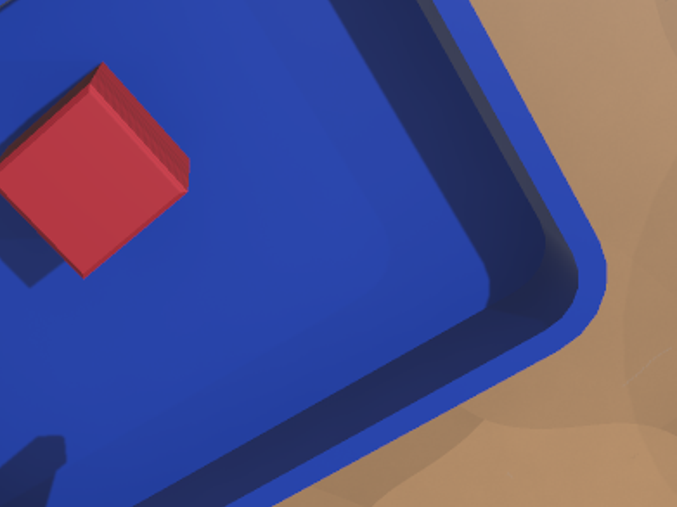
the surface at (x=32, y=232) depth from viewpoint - 23.8 cm.
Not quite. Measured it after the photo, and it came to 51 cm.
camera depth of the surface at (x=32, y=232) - 51 cm.
